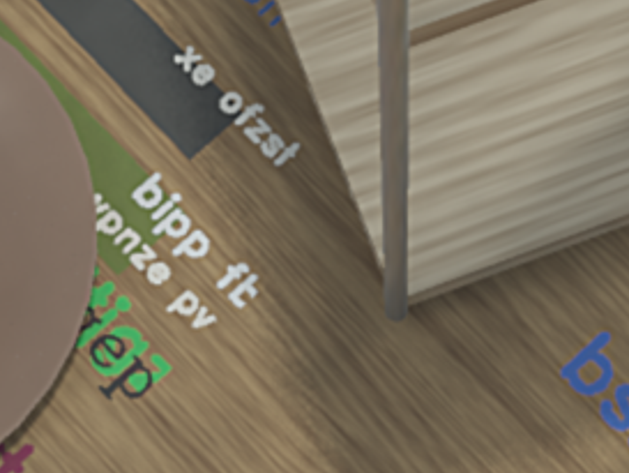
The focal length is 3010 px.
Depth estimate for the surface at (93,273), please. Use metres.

roughly 1.2 m

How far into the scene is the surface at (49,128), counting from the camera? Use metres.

roughly 1.2 m

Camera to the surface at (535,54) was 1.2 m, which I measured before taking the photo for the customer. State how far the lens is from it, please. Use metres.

1.2 m

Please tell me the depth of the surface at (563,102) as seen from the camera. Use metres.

roughly 1.2 m

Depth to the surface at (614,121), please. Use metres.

roughly 1.2 m

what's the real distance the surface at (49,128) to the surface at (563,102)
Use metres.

roughly 0.2 m

